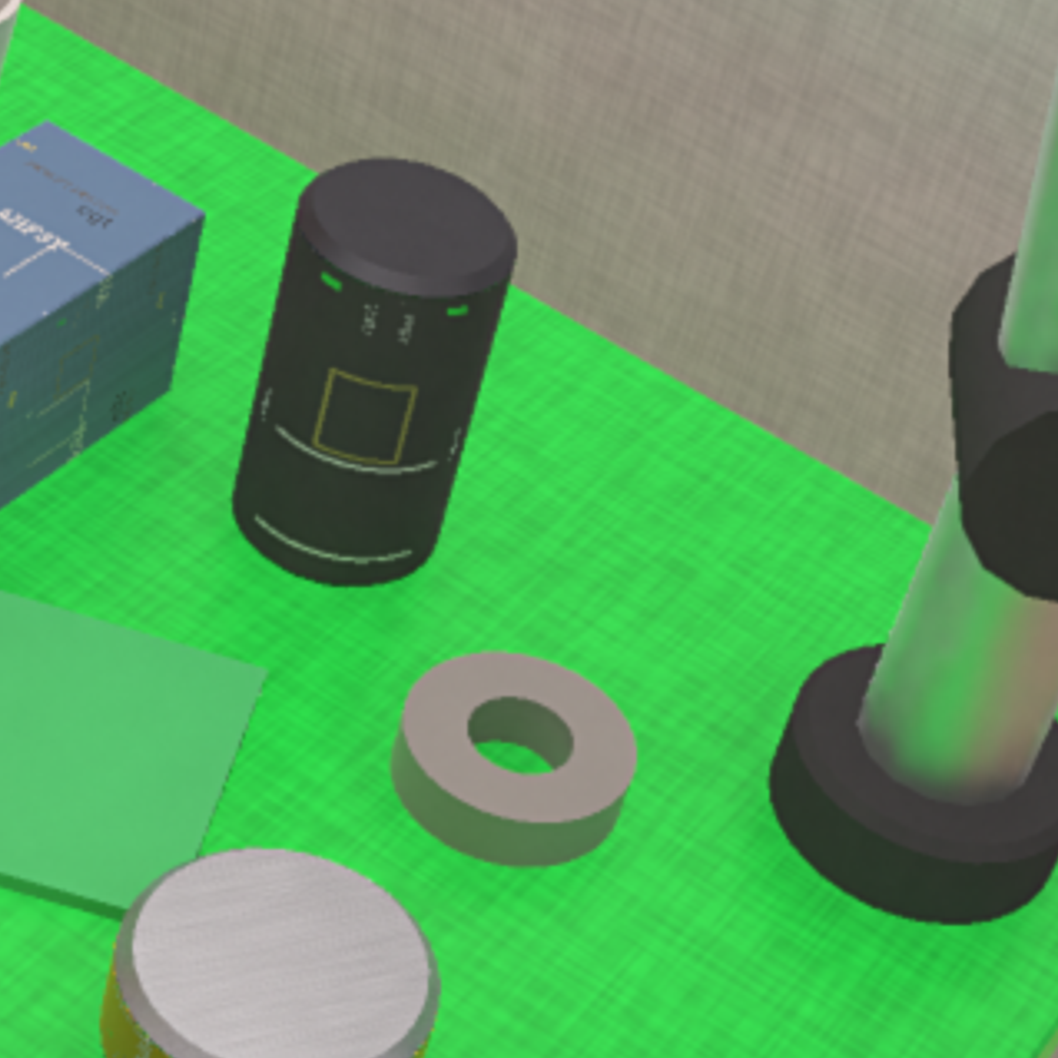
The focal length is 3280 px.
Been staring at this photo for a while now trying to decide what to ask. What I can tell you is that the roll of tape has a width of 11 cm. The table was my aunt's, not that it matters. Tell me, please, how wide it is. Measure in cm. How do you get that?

Real span = 11.0 cm (your figure)
No estimate is needed, so the answer is 11.0 cm.
